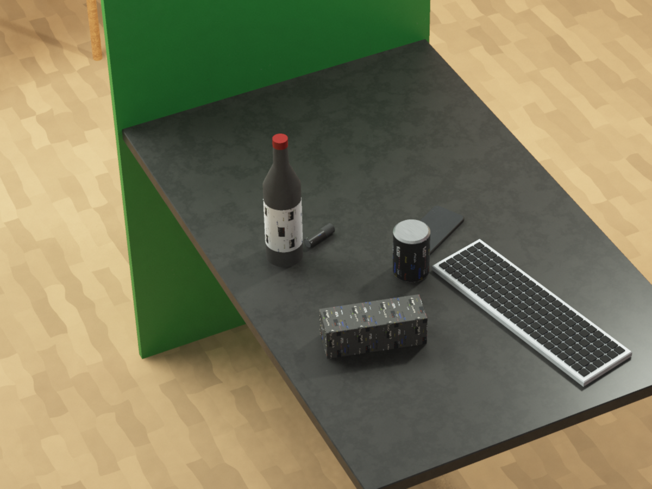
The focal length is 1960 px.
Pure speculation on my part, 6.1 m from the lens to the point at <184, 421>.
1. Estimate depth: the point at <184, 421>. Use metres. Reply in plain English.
Looks like 4.62 m.
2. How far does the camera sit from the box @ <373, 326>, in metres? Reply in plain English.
Approximately 3.74 m.
